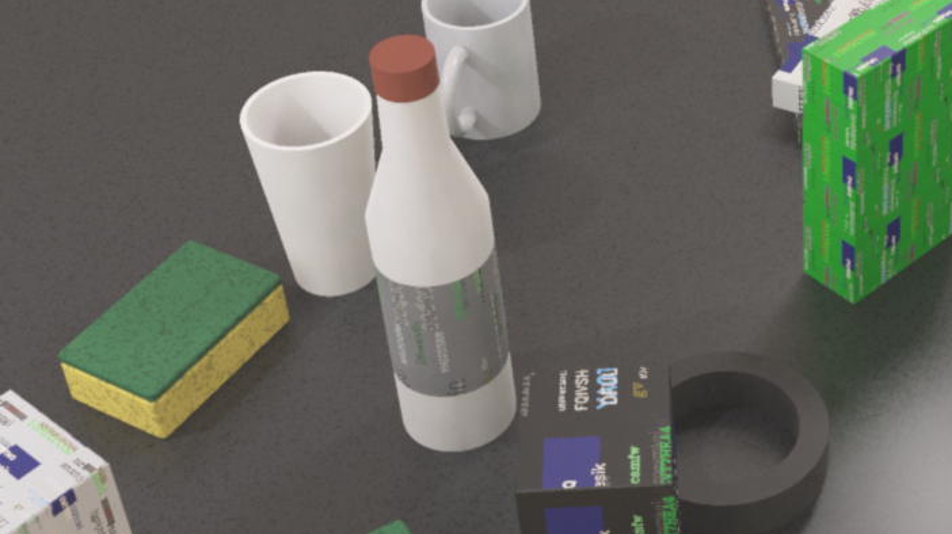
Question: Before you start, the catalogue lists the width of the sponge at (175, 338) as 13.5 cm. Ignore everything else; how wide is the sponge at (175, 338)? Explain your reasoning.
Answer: True size ≈ 13.5 cm (given)
No estimate is needed, so the answer is 13.5 cm.
